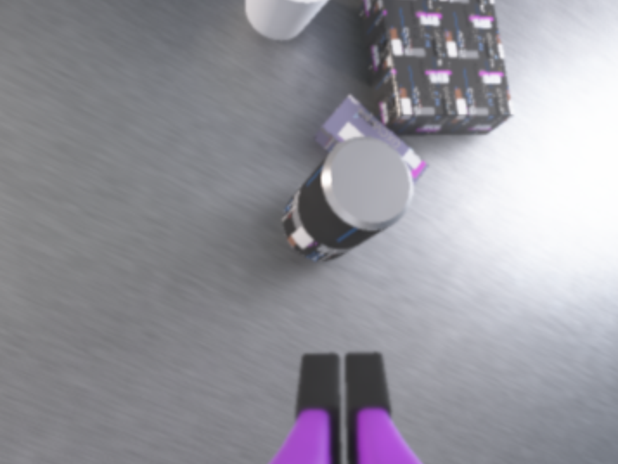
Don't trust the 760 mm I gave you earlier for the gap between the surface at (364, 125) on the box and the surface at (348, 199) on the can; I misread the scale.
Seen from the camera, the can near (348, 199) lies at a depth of 402 mm.
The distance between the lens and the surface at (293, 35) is 551 mm.
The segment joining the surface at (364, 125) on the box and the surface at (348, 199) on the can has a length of 145 mm.
